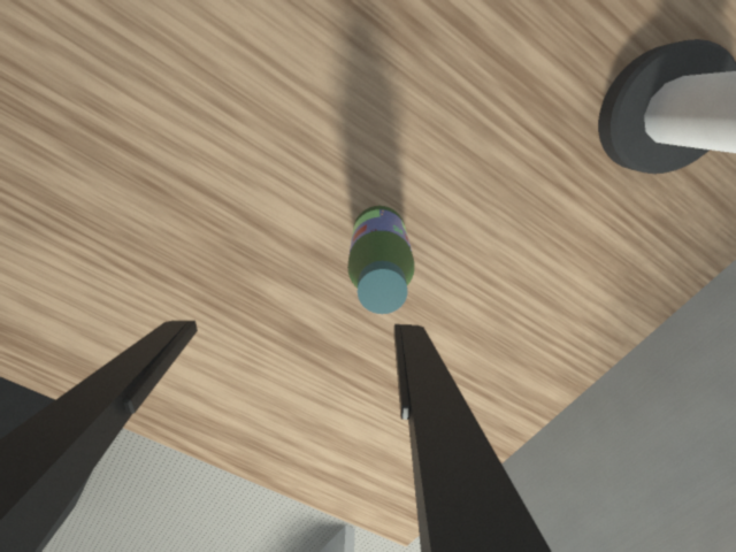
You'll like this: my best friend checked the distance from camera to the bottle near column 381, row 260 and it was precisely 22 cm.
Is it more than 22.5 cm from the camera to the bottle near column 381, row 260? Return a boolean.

false

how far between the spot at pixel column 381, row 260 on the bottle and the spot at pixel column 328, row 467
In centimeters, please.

about 32.1 cm

